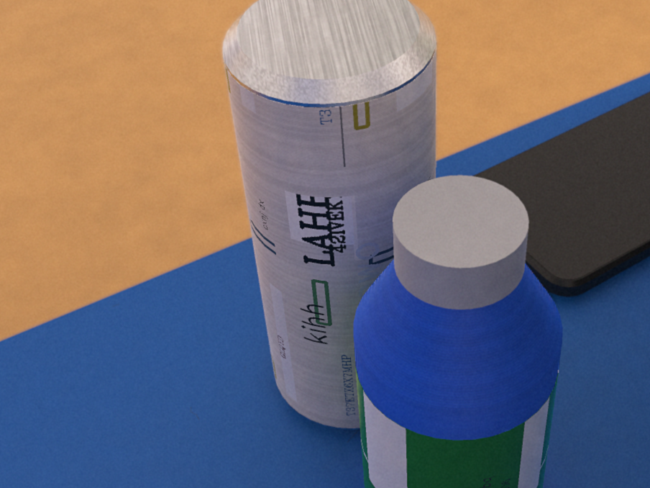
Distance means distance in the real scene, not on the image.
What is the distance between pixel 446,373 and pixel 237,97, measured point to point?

8.3 cm.

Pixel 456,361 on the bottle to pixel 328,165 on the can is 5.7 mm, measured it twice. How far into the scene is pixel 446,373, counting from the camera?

23.2 cm.

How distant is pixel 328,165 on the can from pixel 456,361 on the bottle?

5.7 mm can't be right. It looks like about 5.7 cm.

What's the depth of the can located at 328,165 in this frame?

25 cm.

